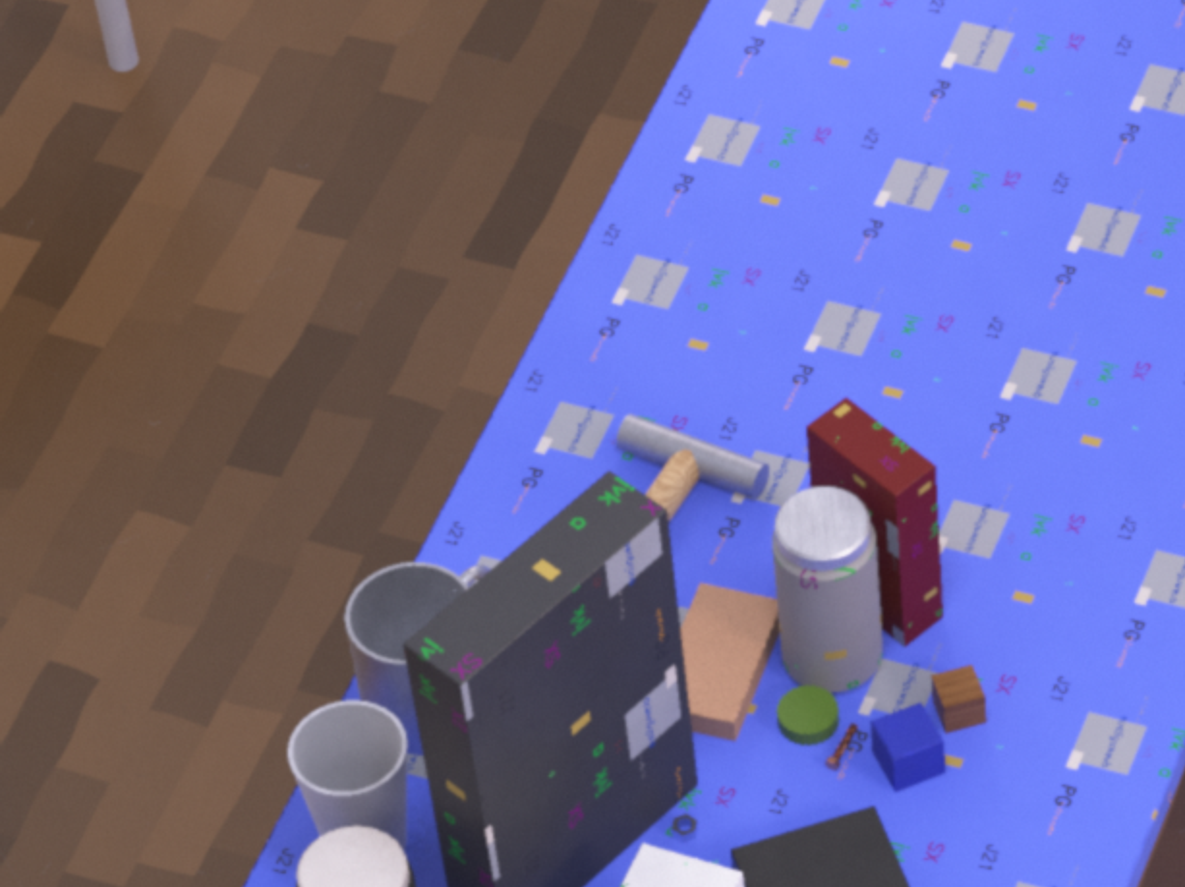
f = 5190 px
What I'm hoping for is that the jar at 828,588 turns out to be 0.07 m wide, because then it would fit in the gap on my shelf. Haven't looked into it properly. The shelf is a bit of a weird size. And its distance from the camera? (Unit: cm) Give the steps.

Real size ≈ 6.8 cm
Endpoints: (778, 593), (878, 585)
Size in pixels = √((878 − 778)² + (593 − 585)²) = 100 px
Distance = focal length × real size ÷ size in pixels = 5190 × 6.8 ÷ 100 = 352.9 cm
